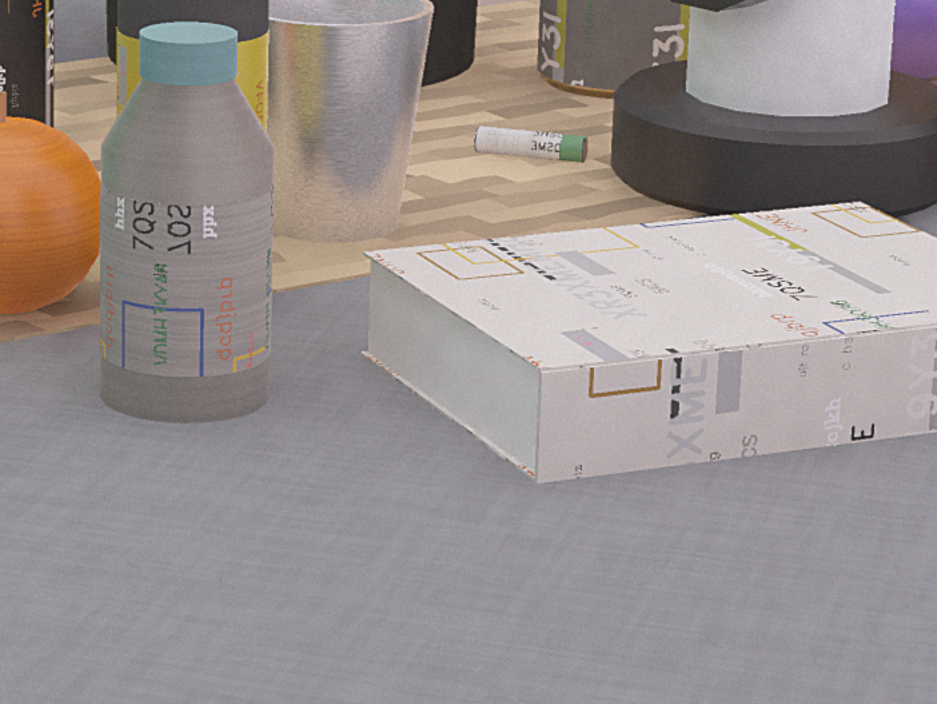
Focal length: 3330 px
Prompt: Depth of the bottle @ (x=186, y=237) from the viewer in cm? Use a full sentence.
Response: Along the camera's viewing axis, the bottle @ (x=186, y=237) is 100.6 cm out.

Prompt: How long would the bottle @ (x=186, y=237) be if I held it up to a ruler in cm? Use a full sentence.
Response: The span of the bottle @ (x=186, y=237) along its longest direction is 12.2 cm.

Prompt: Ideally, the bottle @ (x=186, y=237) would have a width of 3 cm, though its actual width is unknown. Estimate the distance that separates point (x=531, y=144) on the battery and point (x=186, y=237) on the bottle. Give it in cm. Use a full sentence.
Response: The straight-line distance between point (x=531, y=144) on the battery and point (x=186, y=237) on the bottle is 34.7 cm.

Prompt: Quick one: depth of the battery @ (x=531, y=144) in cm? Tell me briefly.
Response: The battery @ (x=531, y=144) sits 132.2 cm from the camera.

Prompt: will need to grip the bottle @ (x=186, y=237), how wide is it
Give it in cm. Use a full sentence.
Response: The physical width of the bottle @ (x=186, y=237) comes out to 5.3 cm.

